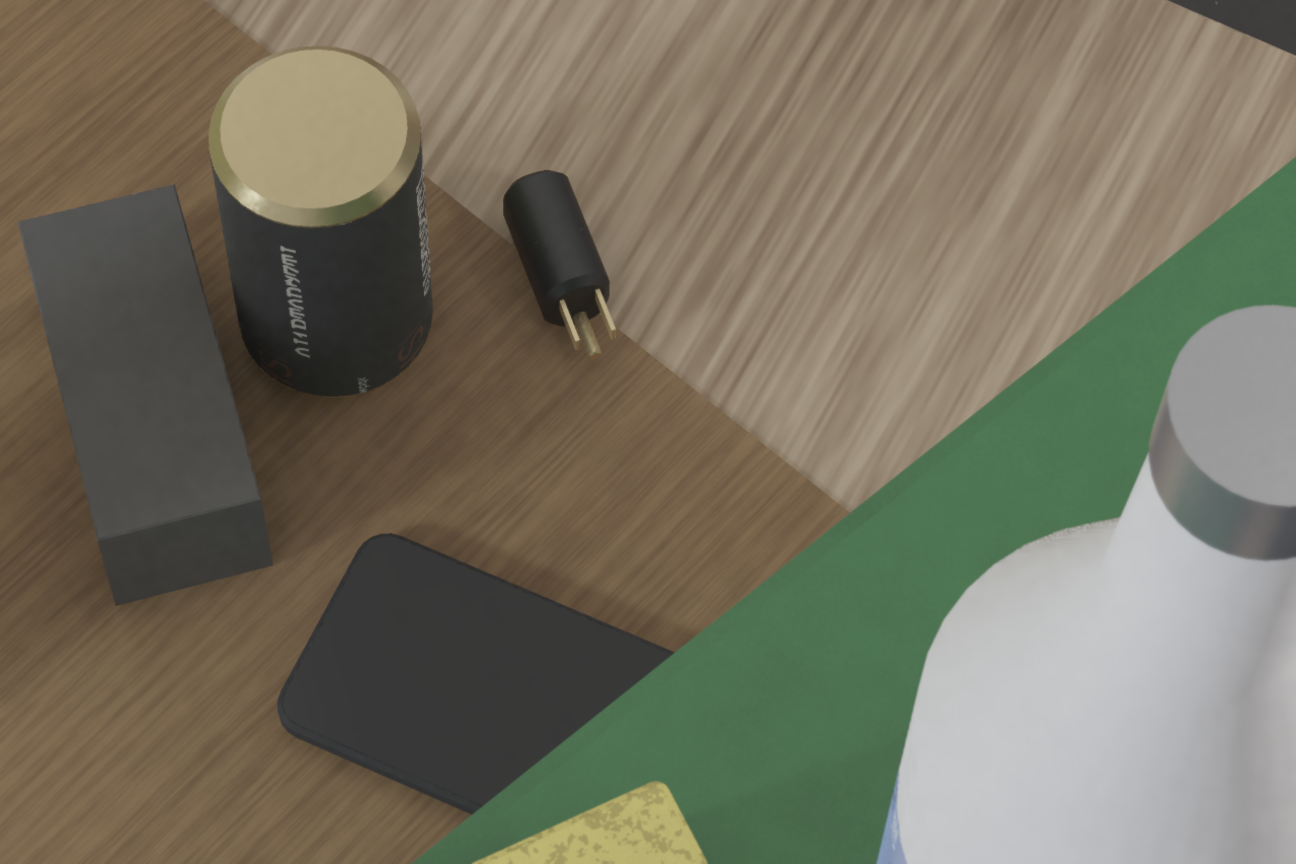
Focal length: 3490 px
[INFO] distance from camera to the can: 107.2 centimeters.
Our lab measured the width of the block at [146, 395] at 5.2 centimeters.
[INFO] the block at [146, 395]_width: 5.2 centimeters.
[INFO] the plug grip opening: 2.5 centimeters.
